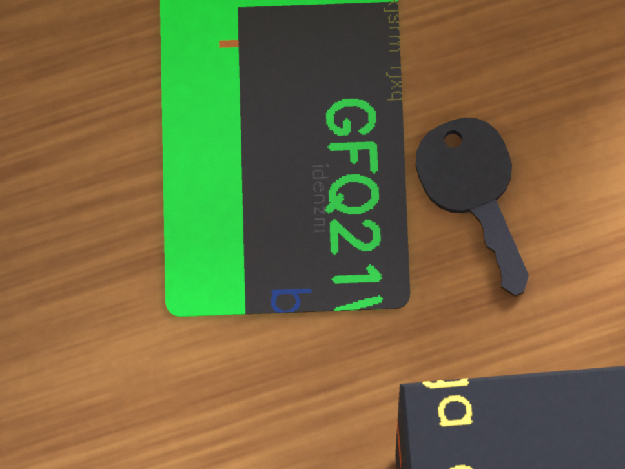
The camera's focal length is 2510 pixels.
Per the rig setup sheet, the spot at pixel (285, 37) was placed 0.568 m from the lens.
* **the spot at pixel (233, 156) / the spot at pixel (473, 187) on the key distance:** 0.054 m
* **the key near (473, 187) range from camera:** 0.557 m
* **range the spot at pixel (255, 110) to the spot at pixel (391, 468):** 0.086 m
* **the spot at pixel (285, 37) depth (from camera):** 0.568 m
